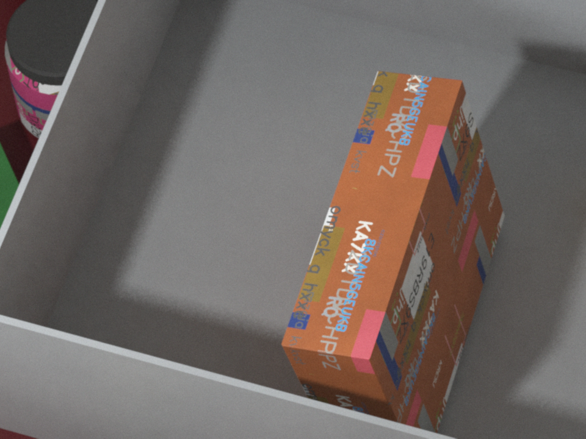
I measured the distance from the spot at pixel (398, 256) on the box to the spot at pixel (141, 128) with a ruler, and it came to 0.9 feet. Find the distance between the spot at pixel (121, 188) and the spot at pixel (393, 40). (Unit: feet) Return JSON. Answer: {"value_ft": 0.7}
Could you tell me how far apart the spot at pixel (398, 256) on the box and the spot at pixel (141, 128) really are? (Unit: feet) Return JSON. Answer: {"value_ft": 0.9}
